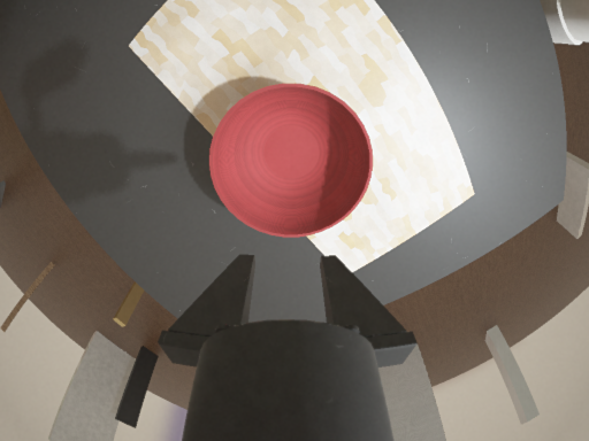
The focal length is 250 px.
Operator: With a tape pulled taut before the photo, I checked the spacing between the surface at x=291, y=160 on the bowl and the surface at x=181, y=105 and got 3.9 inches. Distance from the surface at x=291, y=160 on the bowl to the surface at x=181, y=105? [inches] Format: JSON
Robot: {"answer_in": 3.9}
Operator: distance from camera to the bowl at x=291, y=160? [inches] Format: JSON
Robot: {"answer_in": 7.4}
